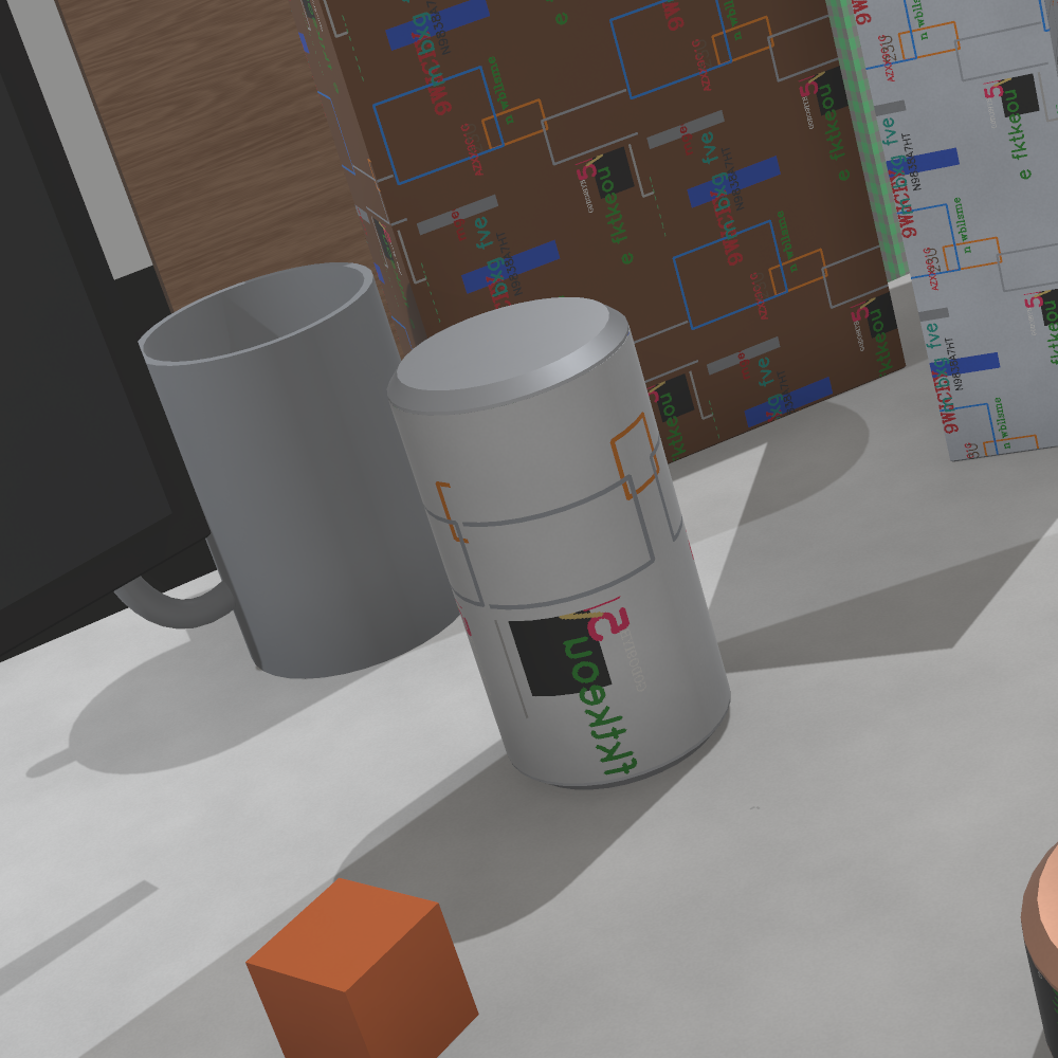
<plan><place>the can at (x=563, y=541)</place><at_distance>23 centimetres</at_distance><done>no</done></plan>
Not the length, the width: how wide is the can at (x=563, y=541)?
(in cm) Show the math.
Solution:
Depth ≈ 54.9 cm
Edges: (451, 583), (678, 507)
Apparent span = √((678 - 451)² + (583 - 507)²) = 239 px
Focal length ≈ 2060 px
Physical span = depth × apparent span / focal length = 54.9 × 239 / 2060 = 6.4 cm
